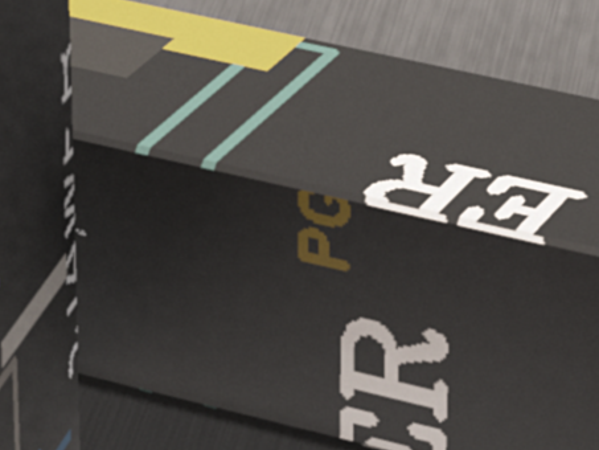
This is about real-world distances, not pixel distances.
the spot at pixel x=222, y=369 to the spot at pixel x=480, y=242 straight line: 0.047 meters
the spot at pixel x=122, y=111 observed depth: 0.574 meters
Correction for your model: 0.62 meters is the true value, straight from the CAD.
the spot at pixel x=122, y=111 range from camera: 0.62 meters
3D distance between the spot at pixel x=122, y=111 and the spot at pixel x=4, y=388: 0.064 meters
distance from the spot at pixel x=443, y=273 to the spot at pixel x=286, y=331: 0.029 meters
